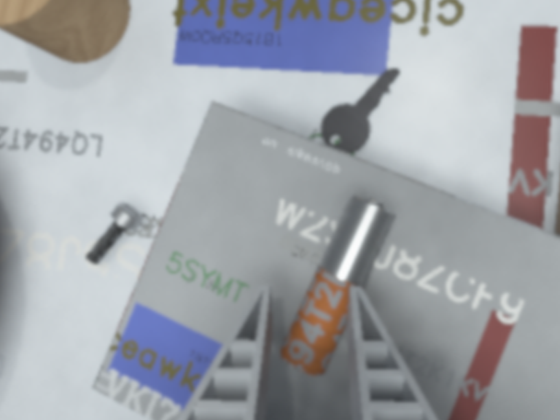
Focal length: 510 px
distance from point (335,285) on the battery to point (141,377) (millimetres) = 73
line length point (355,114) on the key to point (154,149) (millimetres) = 81
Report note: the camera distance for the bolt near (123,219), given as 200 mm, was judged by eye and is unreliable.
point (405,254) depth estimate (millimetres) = 150
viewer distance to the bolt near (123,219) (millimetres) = 196
